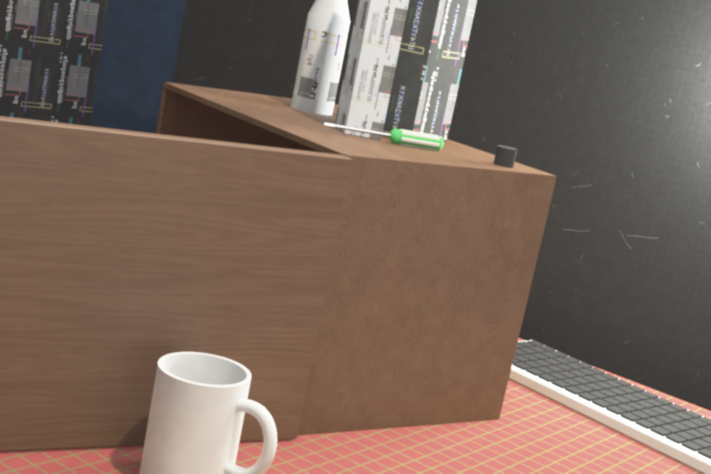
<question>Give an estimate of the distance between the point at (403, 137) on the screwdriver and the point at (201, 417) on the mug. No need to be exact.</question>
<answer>39cm.</answer>
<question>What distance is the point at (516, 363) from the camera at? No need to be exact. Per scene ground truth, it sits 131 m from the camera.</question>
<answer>I think there's been a mix-up: it looks like 131cm, not 131 m.</answer>
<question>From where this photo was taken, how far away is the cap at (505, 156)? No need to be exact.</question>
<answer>110cm.</answer>
